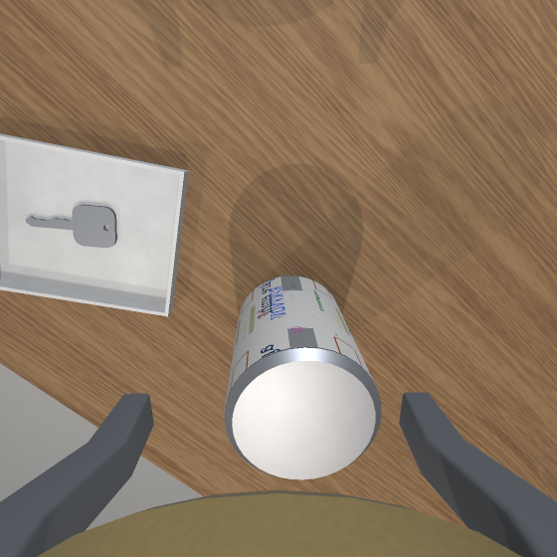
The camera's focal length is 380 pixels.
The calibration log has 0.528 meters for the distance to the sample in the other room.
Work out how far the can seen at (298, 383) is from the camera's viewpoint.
approximately 0.167 meters

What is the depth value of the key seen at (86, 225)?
approximately 0.244 meters

